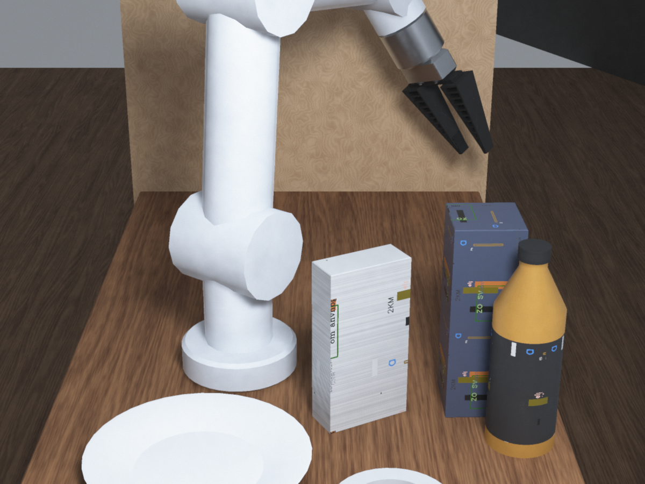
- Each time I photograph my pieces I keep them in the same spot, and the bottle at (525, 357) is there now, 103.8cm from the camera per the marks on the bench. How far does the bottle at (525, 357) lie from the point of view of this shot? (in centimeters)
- 103.8cm
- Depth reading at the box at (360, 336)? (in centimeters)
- ~109.2cm
